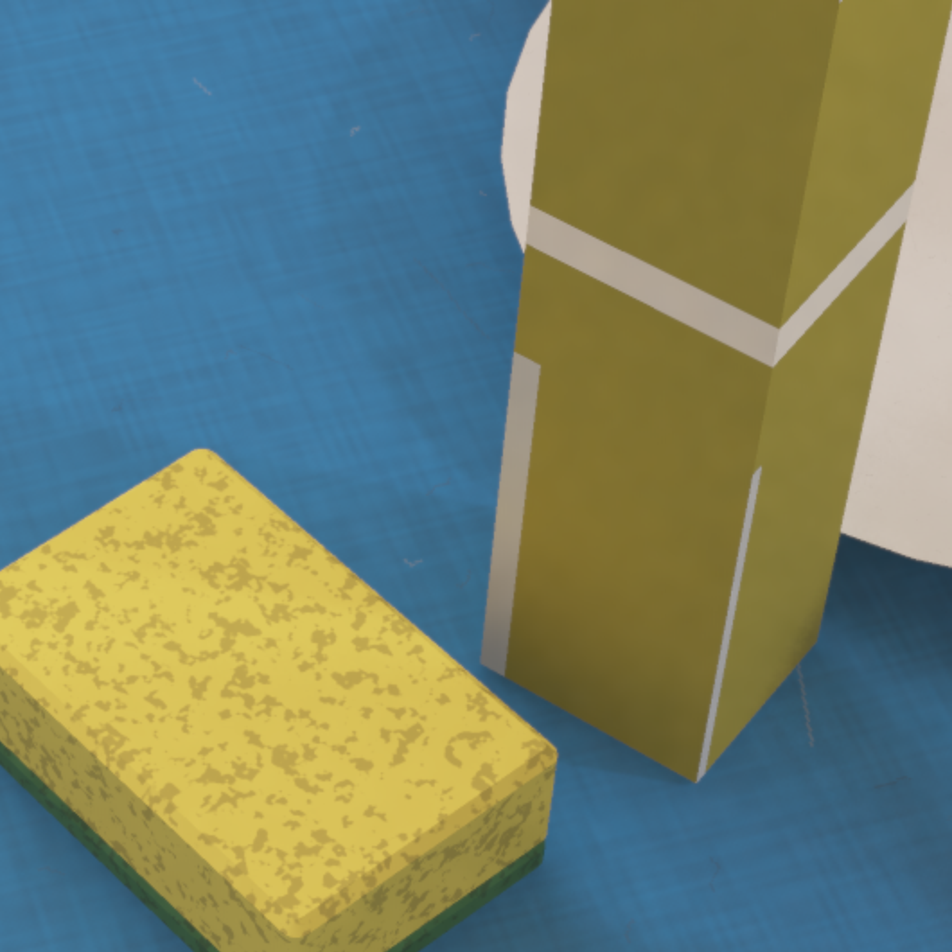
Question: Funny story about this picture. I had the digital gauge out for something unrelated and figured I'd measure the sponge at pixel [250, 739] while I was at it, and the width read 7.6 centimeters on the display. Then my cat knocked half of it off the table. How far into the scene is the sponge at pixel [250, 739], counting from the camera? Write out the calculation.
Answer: Real size: about 7.6 cm, as given
Opposite edges: (112, 871), (378, 595)
Size in the image = sqrt((378 - 112)^2 + (871 - 595)^2) = 383 px
Focal length: about 3890 px
Distance = focal length * real size / size in the image = 3890 * 7.6 / 383 = 77.2 cm
